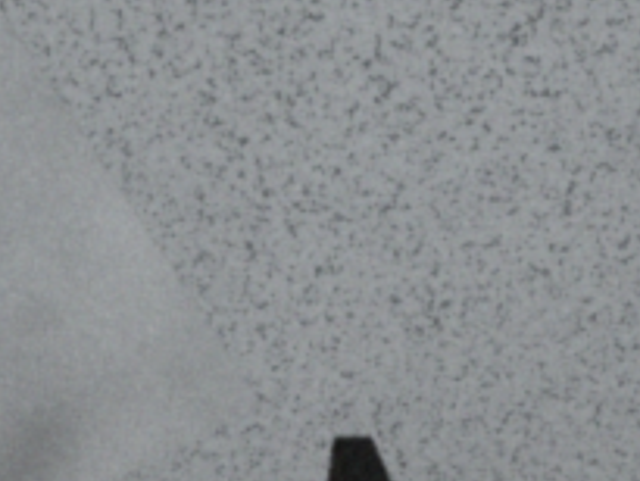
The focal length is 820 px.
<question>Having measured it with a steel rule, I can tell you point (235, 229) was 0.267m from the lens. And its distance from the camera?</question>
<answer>0.267m</answer>
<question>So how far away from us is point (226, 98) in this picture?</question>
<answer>roughly 0.247m</answer>
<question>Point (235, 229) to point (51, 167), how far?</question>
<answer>roughly 0.063m</answer>
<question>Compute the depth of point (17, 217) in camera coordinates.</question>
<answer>roughly 0.246m</answer>
